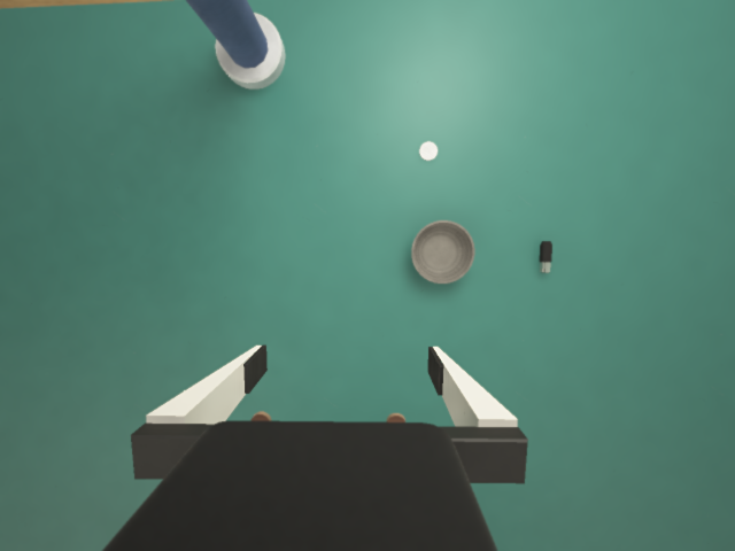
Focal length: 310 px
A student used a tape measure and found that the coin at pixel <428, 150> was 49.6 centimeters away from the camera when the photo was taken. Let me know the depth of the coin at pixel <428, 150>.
49.6 centimeters
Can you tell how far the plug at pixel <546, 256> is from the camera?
50 centimeters
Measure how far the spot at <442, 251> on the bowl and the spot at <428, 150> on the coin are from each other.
16.4 centimeters
